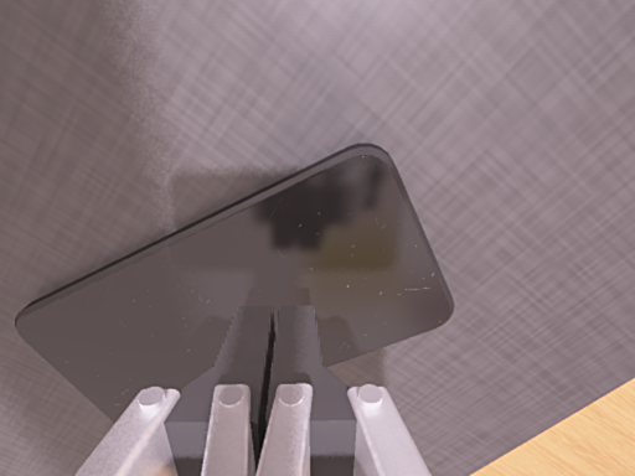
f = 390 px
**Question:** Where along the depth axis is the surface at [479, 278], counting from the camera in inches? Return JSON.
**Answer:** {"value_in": 5.7}

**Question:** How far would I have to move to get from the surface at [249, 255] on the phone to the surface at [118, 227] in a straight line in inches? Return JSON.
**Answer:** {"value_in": 1.9}

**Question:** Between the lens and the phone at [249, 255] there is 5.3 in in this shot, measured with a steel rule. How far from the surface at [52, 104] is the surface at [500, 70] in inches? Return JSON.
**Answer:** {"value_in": 5.3}

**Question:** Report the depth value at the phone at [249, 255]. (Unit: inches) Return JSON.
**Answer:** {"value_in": 5.3}

